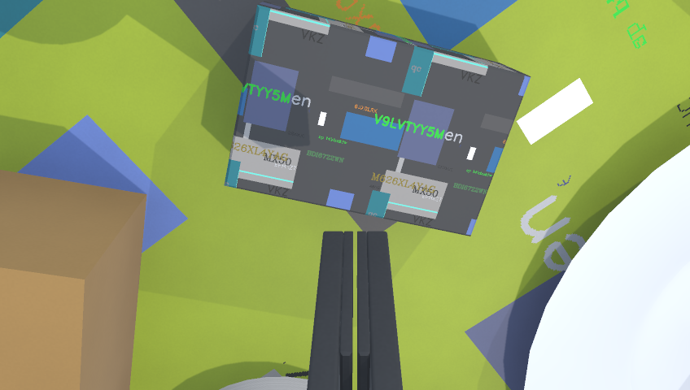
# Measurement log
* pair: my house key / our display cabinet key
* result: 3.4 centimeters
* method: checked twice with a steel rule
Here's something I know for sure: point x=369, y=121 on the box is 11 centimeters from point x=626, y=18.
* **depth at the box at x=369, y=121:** 17.6 centimeters.
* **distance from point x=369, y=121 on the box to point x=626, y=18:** 11 centimeters.
